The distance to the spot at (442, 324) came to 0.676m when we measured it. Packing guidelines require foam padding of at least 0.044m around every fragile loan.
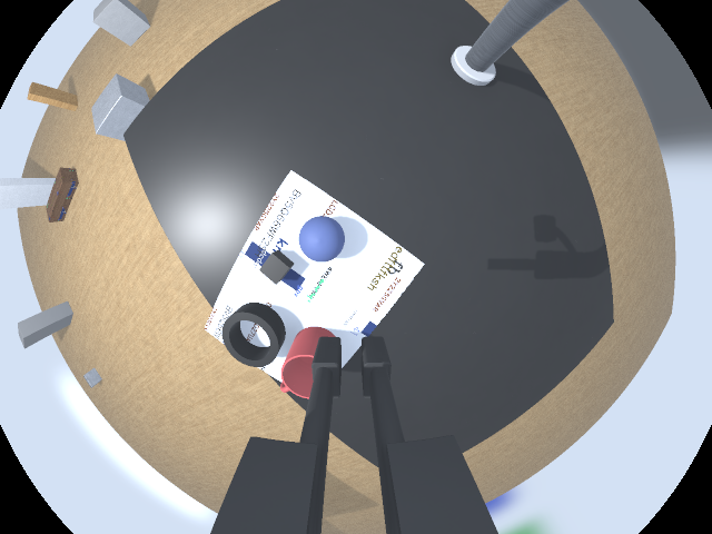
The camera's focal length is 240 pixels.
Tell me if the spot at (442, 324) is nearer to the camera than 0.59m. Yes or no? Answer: No
